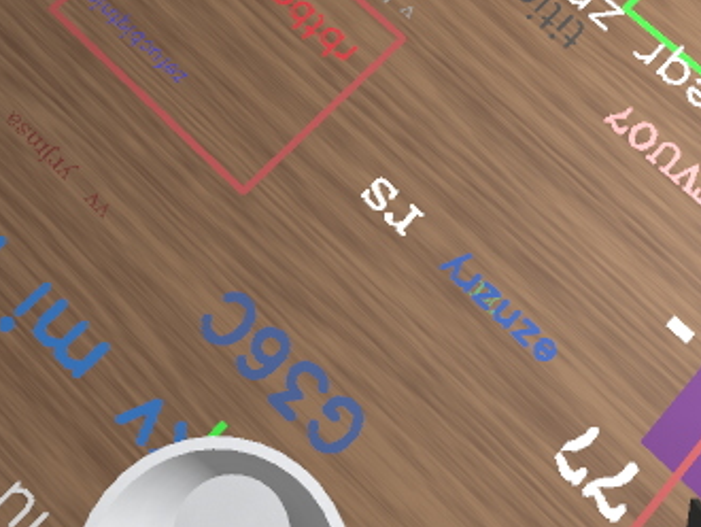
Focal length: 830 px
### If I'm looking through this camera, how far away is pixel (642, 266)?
328 millimetres

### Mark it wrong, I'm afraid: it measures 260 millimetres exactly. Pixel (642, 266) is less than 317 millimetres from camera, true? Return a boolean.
true

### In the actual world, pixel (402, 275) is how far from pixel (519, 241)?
38 millimetres

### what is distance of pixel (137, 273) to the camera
245 millimetres

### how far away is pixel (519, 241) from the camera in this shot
258 millimetres

